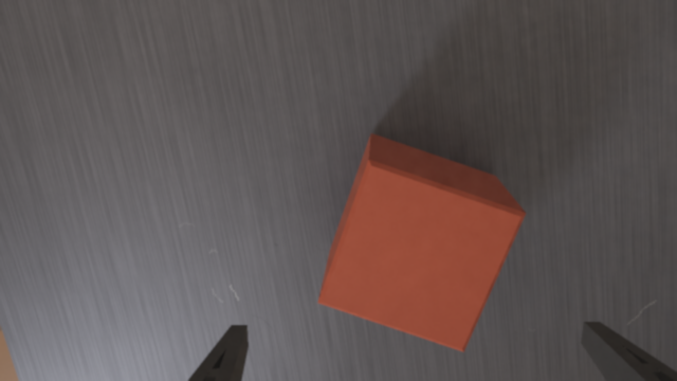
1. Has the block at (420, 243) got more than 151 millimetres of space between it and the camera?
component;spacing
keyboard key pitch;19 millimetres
Yep
